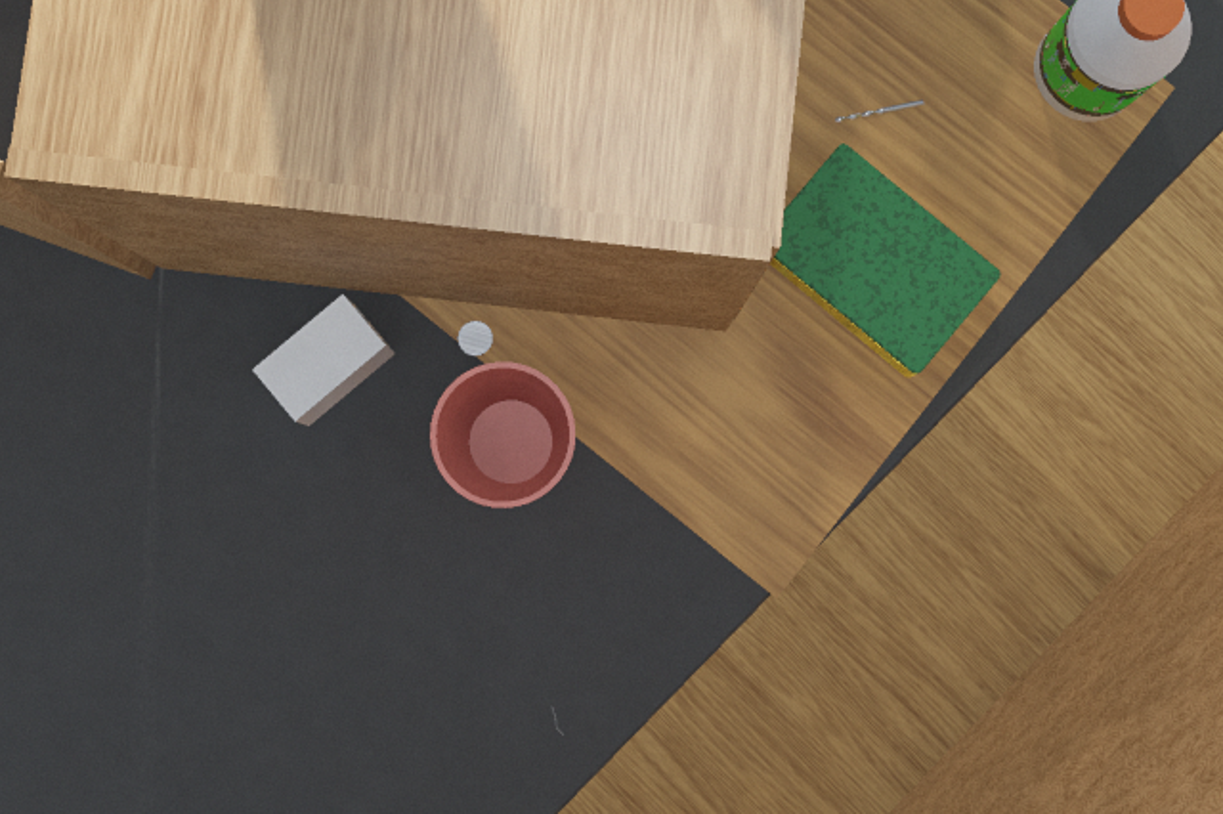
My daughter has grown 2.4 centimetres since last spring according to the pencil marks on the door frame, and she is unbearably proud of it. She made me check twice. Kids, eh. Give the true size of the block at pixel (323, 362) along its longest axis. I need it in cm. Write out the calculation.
Distance from the camera ≈ 110.5 cm
Opposite edges: (277, 400), (369, 323)
Size in pixels = √((369 − 277)² + (400 − 323)²) = 120 px
Focal length ≈ 2070 px
Actual size = distance from the camera × size in pixels ÷ focal length = 110.5 × 120 ÷ 2070 = 6.4 cm
